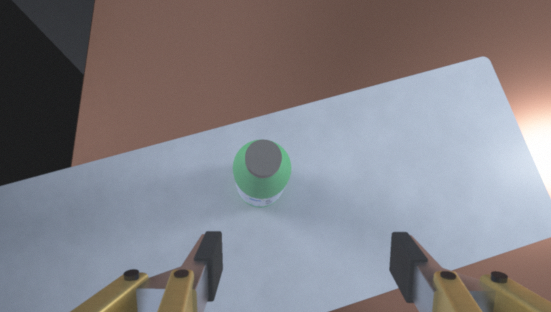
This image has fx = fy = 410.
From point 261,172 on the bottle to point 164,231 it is 18 cm.
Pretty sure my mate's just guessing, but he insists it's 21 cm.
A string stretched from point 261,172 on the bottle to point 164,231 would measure 18 cm.
